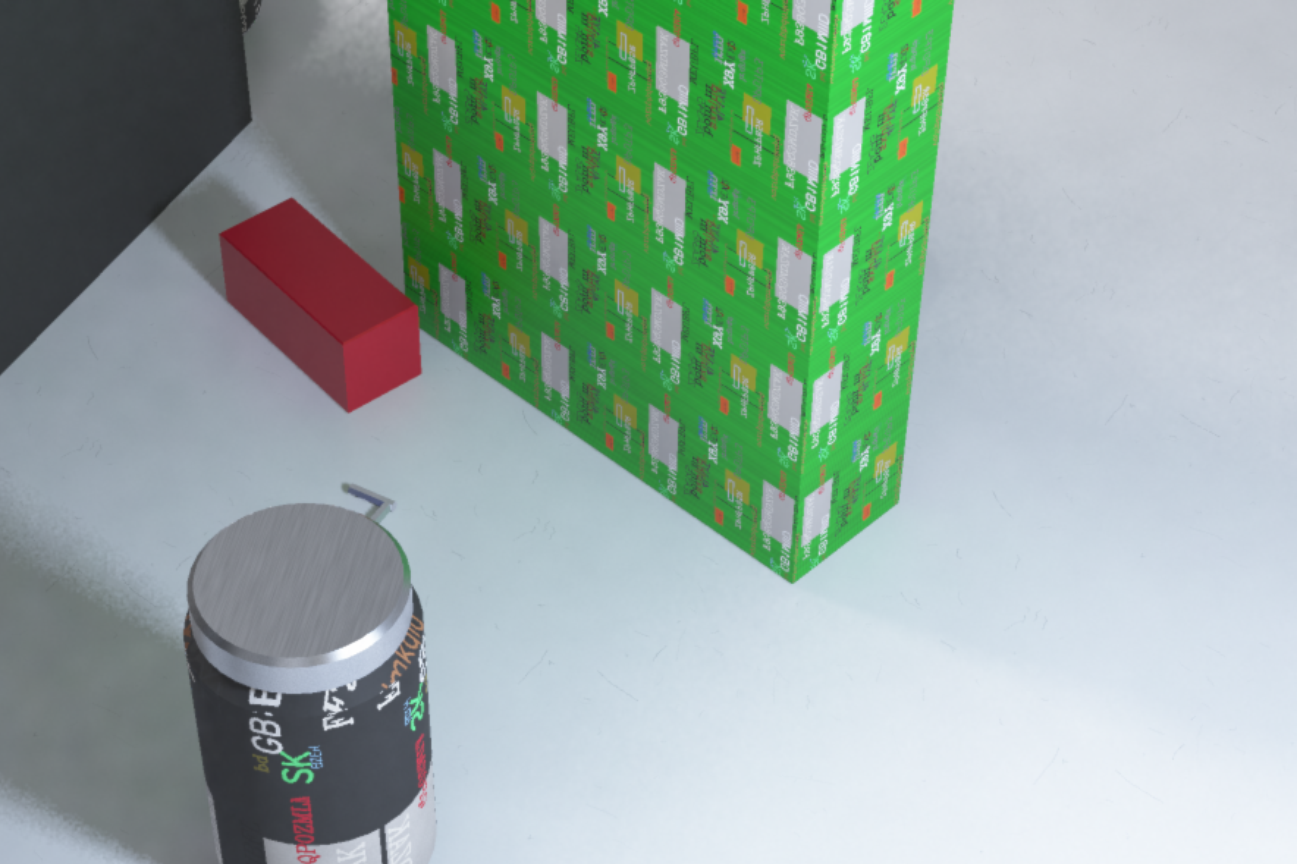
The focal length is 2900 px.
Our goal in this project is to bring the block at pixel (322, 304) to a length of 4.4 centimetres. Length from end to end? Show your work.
Distance from the camera ≈ 106.0 cm
Edge pixels: (237, 225), (406, 381)
Size in the image = √((406 - 237)² + (381 - 225)²) = 230 px
Real size = distance from the camera · size in the image / focal length = 106.0 · 230 / 2900 = 8.4 cm
